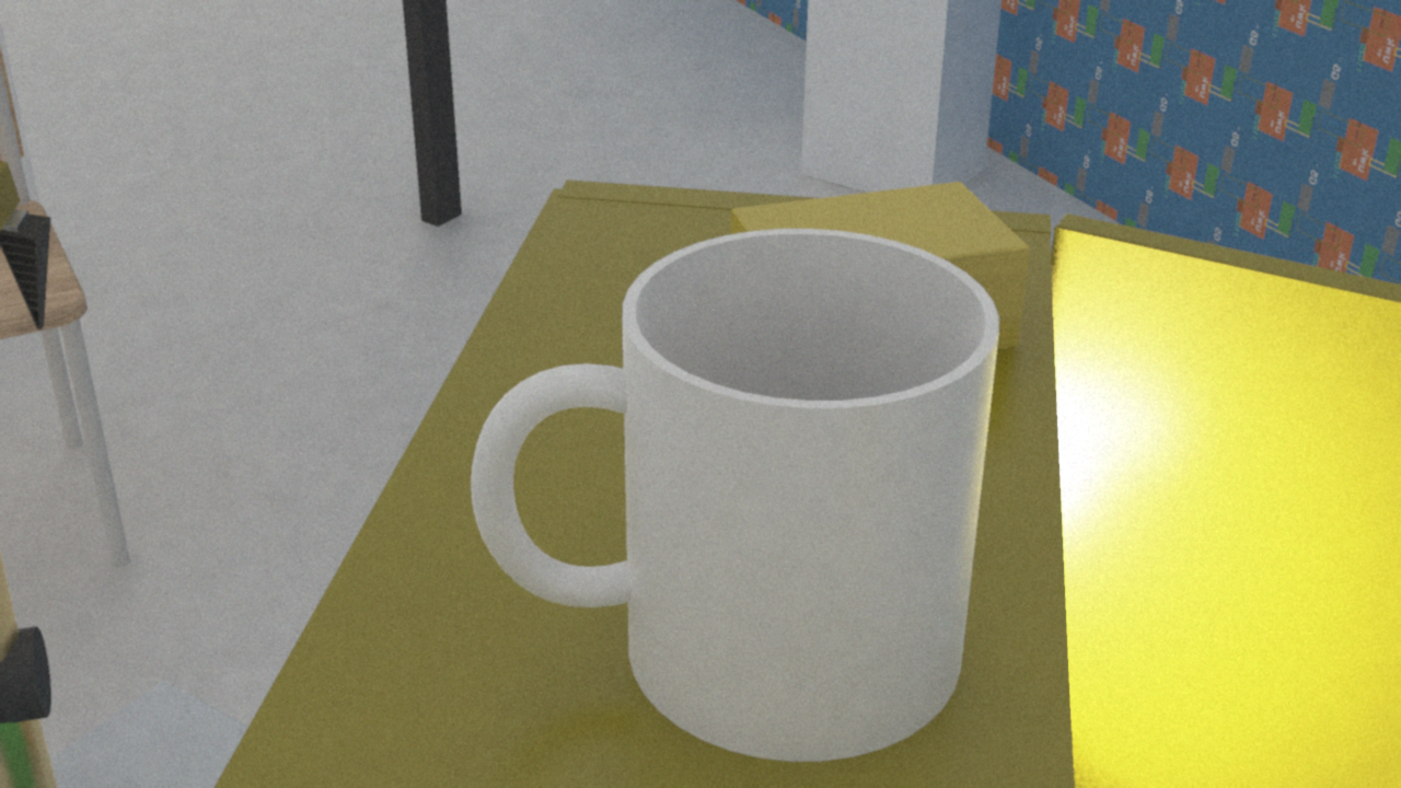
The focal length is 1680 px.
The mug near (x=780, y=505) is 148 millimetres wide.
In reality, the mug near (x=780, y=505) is 148 millimetres wide.
